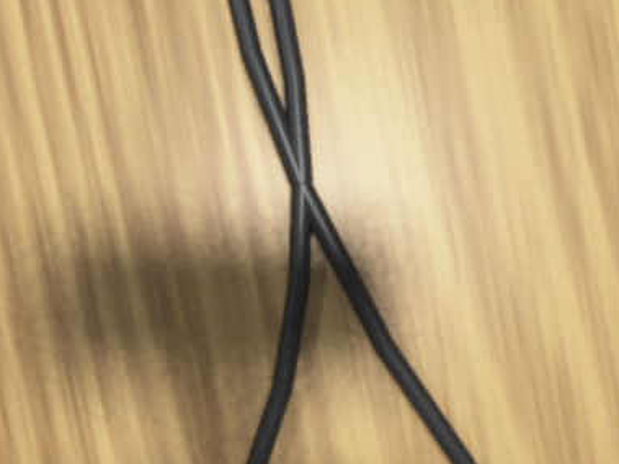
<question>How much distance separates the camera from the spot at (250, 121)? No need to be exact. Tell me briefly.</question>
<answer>Maybe 13 centimeters.</answer>
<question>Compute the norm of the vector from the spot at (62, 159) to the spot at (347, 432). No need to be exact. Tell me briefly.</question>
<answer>They're about 8 centimeters apart.</answer>
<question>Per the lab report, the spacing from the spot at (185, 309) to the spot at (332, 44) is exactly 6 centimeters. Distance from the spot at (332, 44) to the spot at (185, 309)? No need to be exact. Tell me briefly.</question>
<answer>6 centimeters</answer>
